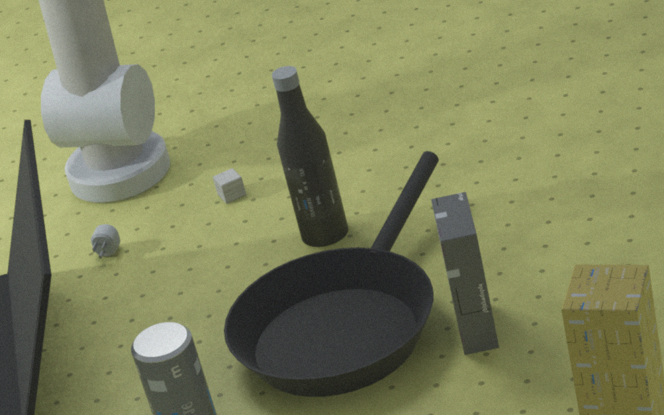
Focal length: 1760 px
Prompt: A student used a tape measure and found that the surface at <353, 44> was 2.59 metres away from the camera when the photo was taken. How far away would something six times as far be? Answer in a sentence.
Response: That would be 15.54 metres.

